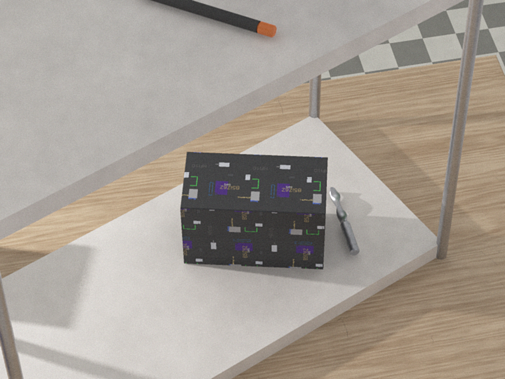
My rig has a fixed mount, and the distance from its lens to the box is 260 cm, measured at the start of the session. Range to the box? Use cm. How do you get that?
Distance = 260.0 cm (your figure)
Answer: 260.0 cm
